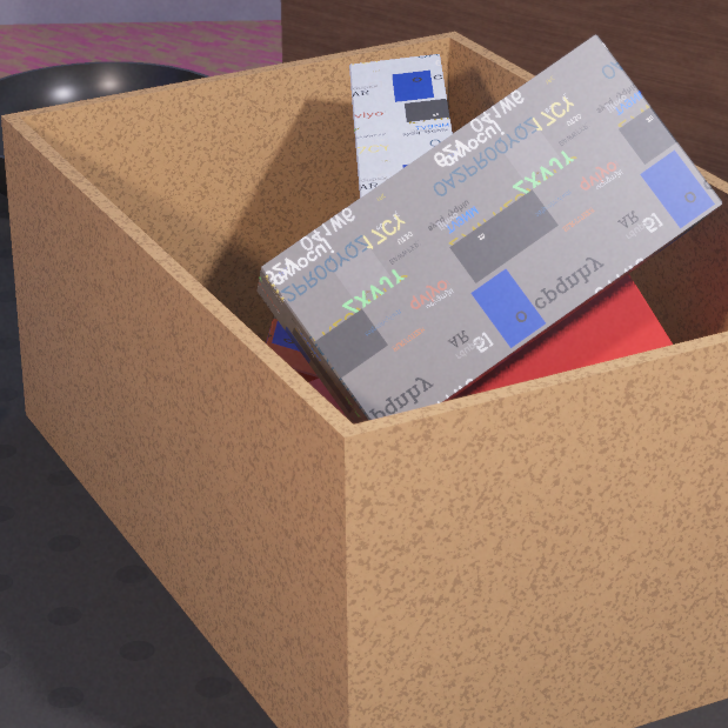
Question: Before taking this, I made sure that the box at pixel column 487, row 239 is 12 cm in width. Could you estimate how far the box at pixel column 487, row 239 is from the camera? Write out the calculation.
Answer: Real size = 12.0 cm, as given
Opposite edges: (424, 154), (548, 330)
Size in the image = sqrt((548 - 424)^2 + (330 - 154)^2) = 215 px
Focal length: about 2260 px
Distance from the camera = focal length * real size / size in the image = 2260 * 12.0 / 215 = 126.1 cm
